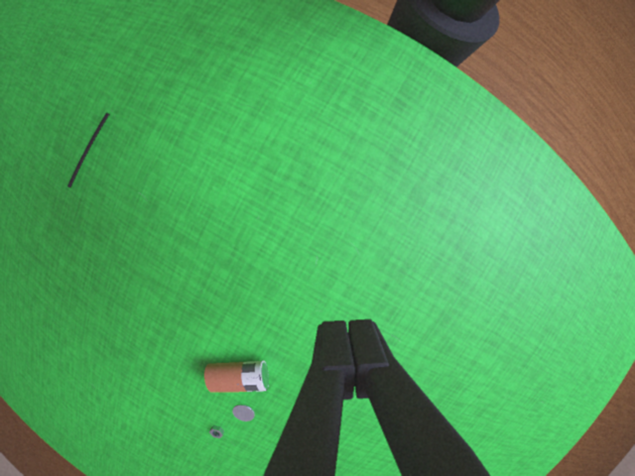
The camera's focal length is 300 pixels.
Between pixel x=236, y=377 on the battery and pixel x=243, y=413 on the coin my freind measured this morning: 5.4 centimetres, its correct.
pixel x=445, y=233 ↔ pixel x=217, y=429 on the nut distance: 23.9 centimetres
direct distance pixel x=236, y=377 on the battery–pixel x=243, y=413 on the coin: 5.4 centimetres
